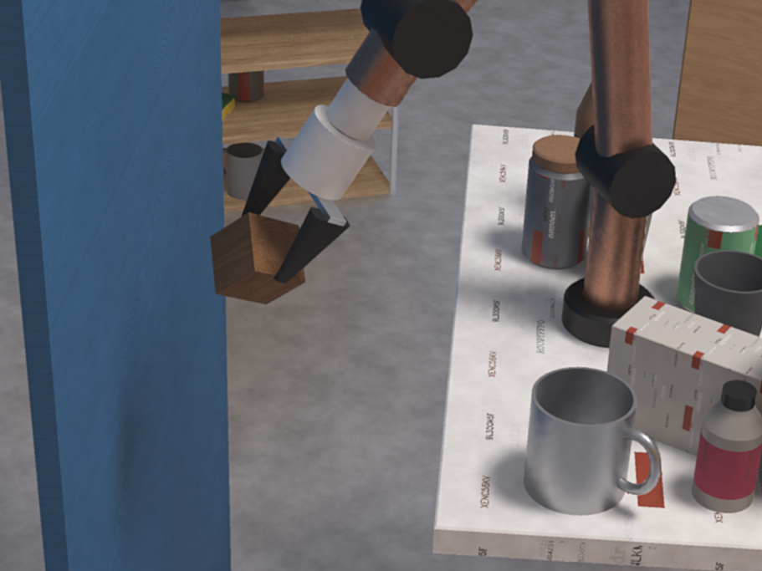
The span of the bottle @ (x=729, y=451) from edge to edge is 5 centimetres.
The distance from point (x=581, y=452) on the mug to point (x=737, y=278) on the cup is 36 centimetres.
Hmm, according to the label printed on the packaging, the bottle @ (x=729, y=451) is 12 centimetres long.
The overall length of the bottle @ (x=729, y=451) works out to 12 centimetres.
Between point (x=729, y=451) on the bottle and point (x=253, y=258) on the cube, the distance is 44 centimetres.
